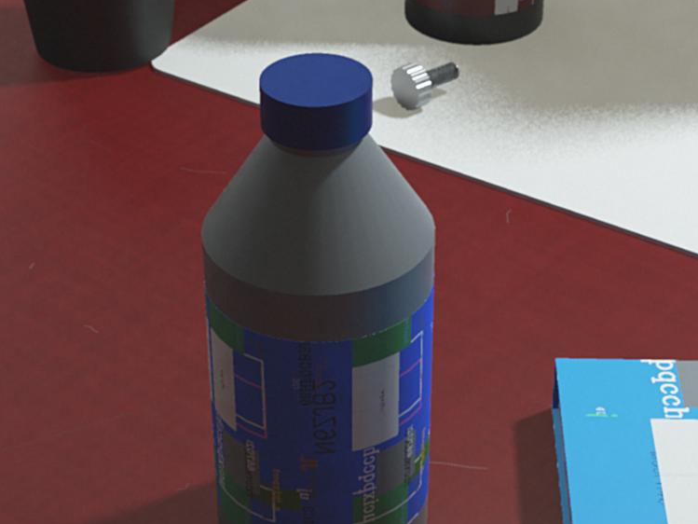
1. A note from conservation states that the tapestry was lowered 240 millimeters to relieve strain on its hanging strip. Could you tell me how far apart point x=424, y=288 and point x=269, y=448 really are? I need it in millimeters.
63 millimeters
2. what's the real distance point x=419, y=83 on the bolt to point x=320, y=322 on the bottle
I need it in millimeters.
298 millimeters
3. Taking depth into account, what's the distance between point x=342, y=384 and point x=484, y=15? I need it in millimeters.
358 millimeters
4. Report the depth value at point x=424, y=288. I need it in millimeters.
497 millimeters
